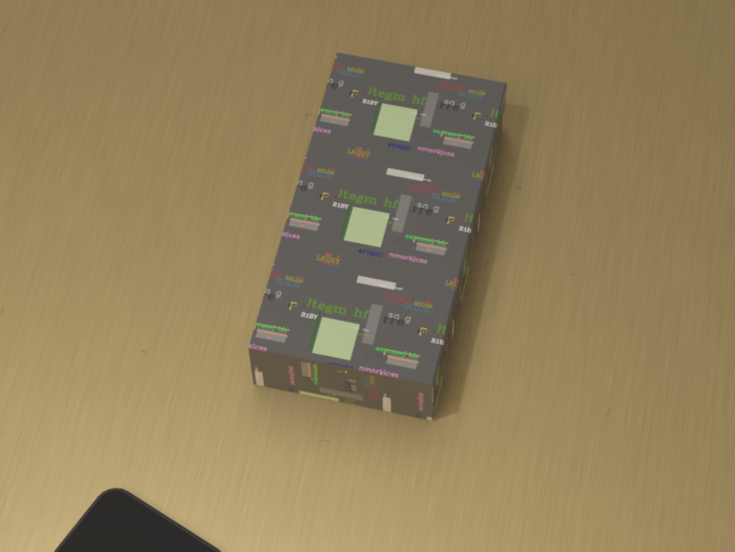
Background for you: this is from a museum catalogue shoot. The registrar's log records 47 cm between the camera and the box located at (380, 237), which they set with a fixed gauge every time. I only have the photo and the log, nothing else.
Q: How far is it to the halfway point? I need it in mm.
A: 235 millimetres
